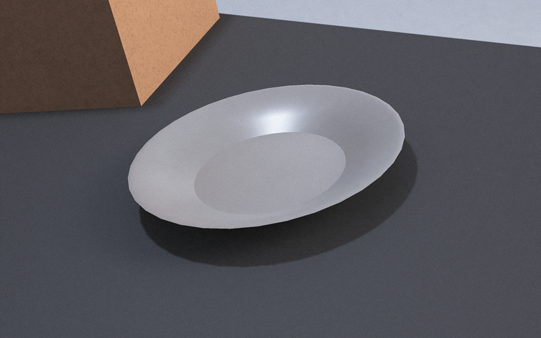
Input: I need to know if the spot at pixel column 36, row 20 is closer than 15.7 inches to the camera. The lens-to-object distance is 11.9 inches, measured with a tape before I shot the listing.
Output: yes
